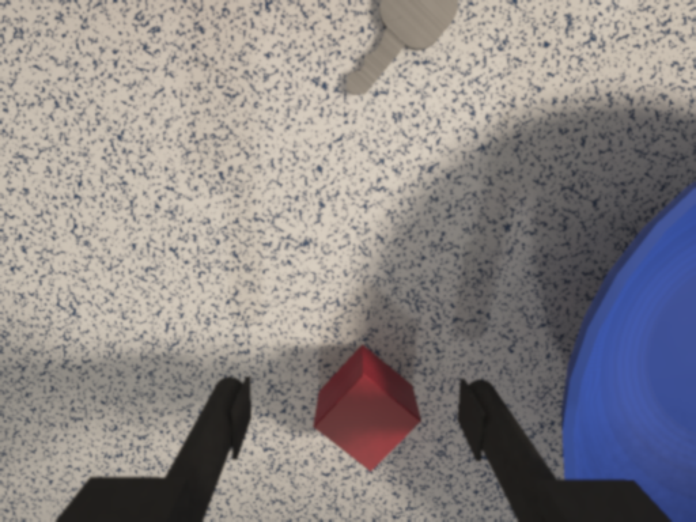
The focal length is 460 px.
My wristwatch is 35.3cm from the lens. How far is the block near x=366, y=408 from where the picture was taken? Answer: 15.1cm
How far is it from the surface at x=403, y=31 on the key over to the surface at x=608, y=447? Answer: 15.8cm
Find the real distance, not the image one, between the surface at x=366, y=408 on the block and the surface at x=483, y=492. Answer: 7.5cm
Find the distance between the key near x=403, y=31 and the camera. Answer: 14.8cm
